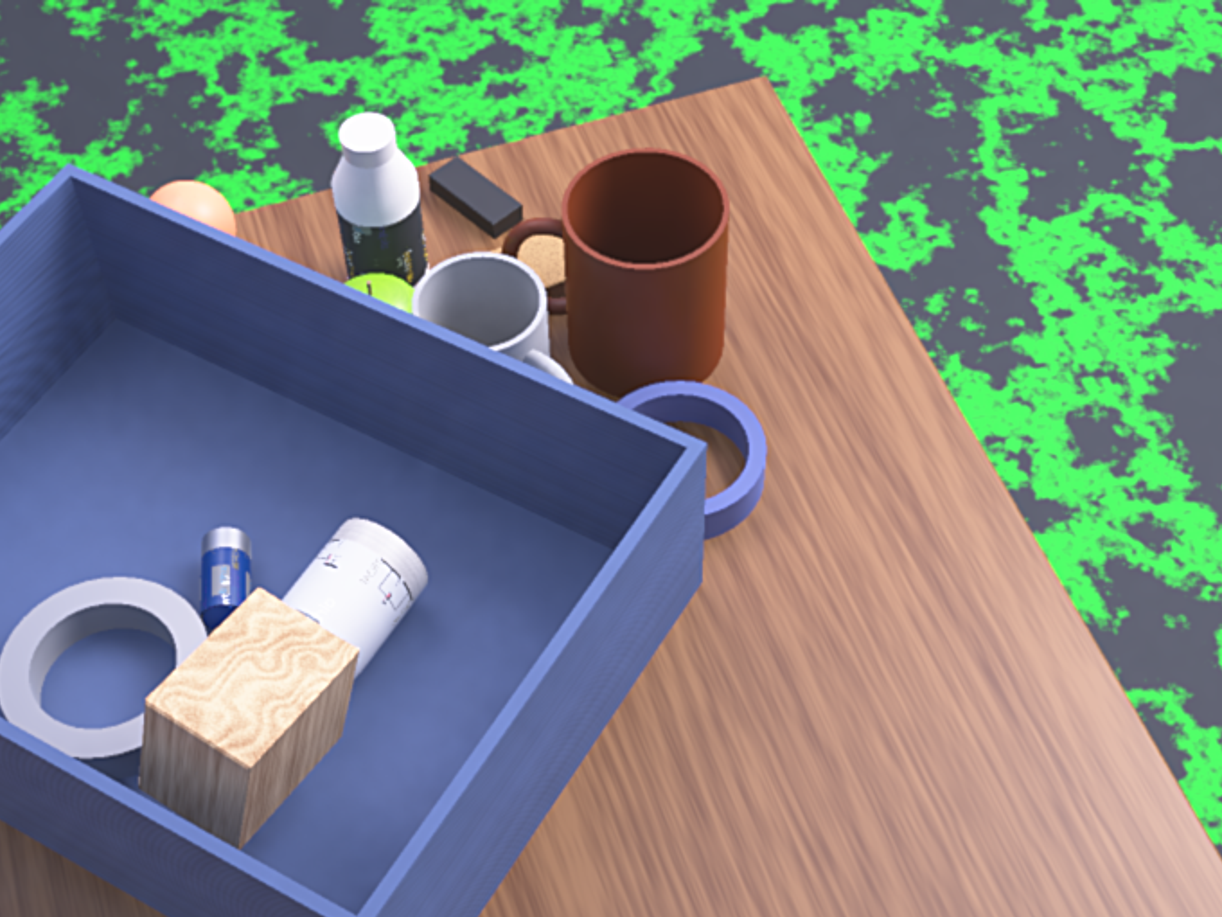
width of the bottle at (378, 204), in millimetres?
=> Just about 45 millimeters.
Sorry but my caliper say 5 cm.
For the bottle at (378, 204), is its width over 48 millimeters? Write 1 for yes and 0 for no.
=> 1
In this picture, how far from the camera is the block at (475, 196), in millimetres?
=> The camera is 1374 millimeters from the block at (475, 196).
